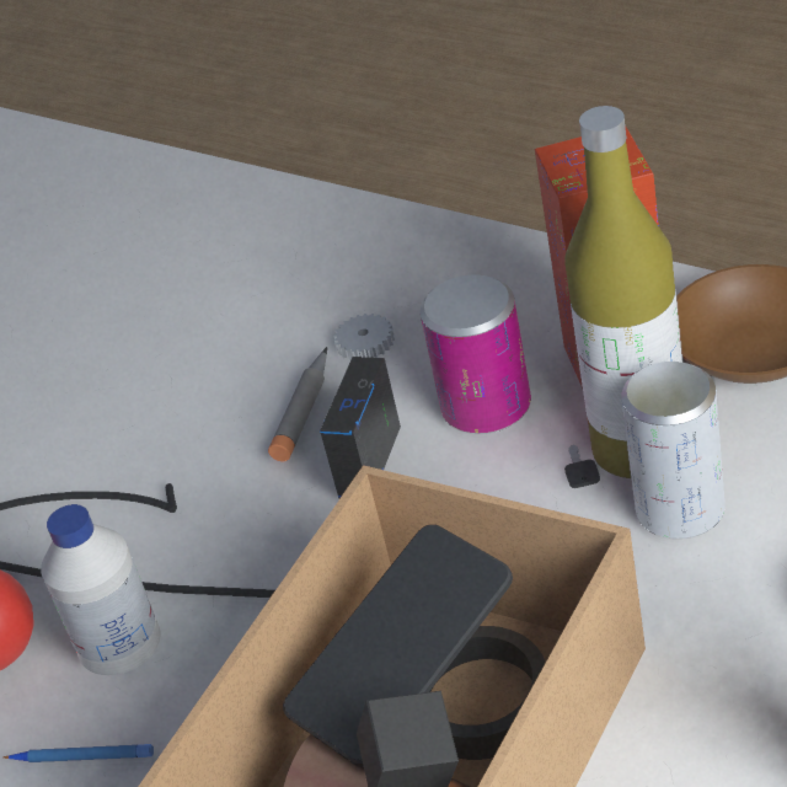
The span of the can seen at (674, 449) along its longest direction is 0.13 meters.
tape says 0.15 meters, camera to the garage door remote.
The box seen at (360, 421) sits 1.36 meters from the camera.
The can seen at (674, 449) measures 0.06 meters across.
